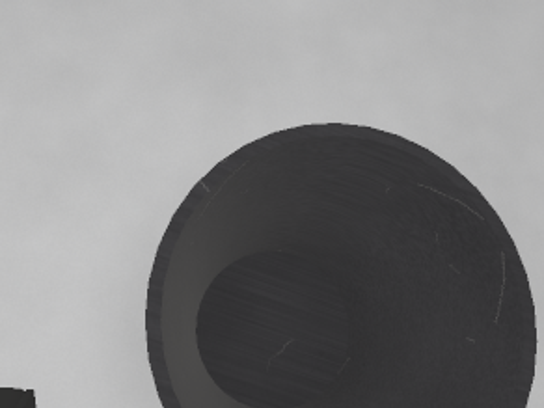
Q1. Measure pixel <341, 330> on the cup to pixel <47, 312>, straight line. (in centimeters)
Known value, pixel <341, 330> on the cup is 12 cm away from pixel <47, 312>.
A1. 12

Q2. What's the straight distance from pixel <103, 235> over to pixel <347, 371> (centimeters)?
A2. 11.4

